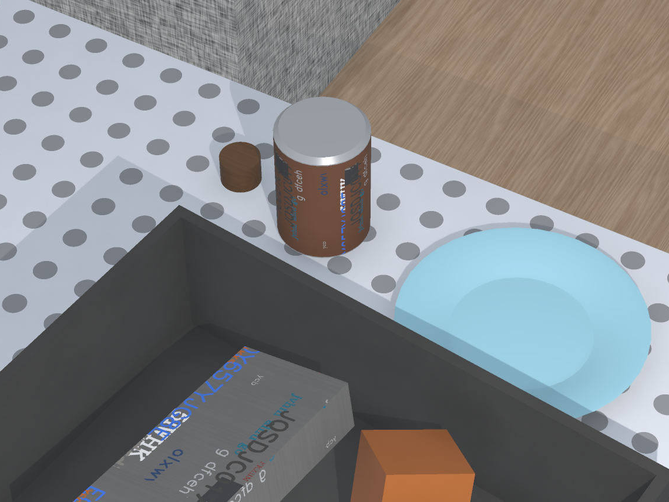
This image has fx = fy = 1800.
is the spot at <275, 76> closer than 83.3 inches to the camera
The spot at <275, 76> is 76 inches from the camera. yes
